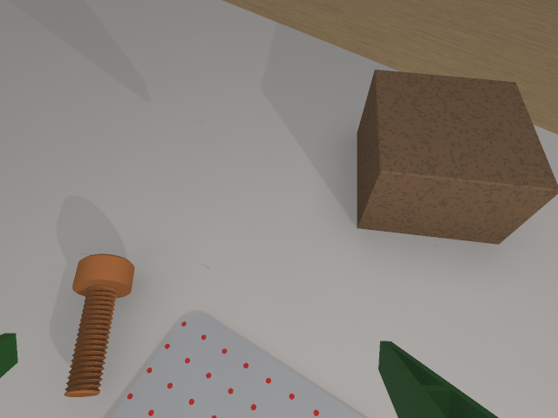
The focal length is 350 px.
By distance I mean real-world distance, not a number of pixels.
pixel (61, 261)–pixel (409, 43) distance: 176 cm
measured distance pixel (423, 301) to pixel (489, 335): 4 cm
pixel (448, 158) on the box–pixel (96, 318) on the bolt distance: 21 cm
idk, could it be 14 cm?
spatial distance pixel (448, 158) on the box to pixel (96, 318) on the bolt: 21 cm
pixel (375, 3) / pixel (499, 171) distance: 196 cm
